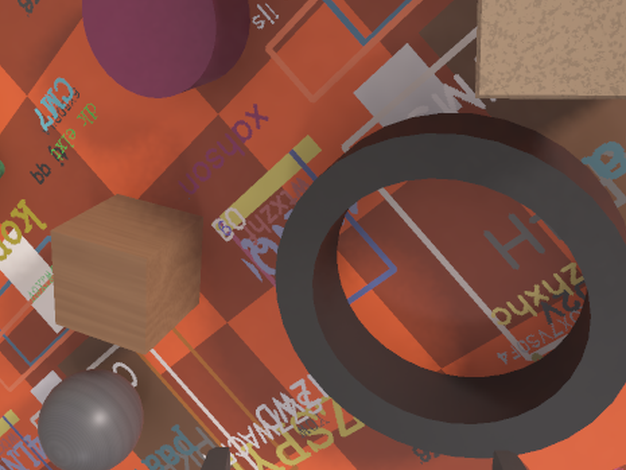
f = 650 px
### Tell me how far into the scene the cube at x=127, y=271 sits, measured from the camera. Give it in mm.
201 mm

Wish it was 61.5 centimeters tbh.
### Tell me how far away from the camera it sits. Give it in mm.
201 mm

